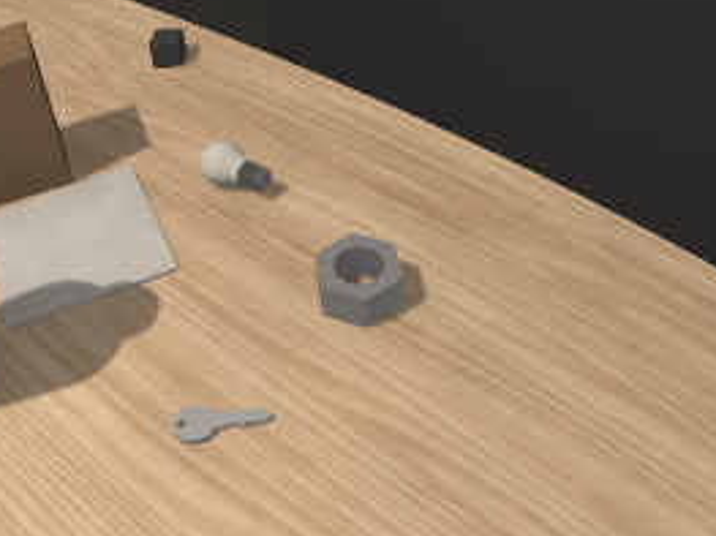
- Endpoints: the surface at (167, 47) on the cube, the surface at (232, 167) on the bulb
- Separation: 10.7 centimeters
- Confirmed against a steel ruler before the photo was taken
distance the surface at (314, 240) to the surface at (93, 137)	12.6 centimeters
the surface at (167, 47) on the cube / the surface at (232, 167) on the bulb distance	10.7 centimeters
